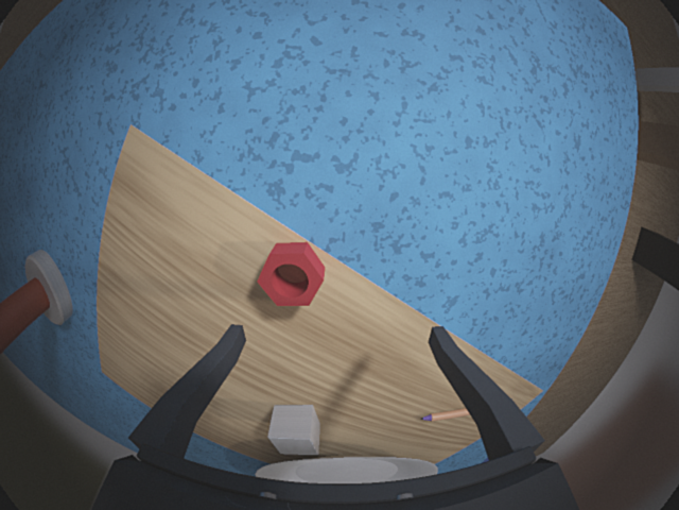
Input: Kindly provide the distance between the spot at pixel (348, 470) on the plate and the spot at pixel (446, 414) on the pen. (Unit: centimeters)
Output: about 17.9 cm
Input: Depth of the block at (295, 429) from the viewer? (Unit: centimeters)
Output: about 17.8 cm
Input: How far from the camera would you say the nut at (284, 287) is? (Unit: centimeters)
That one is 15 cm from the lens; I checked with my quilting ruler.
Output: 15 cm
